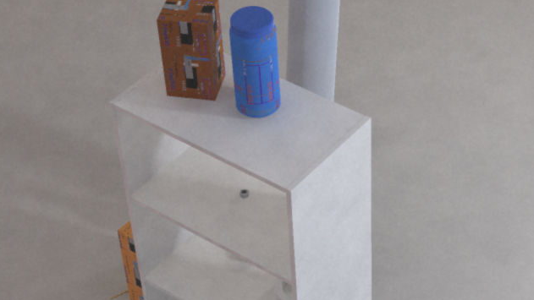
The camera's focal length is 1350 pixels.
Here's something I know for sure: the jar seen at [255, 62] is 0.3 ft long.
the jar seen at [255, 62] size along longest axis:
0.3 ft
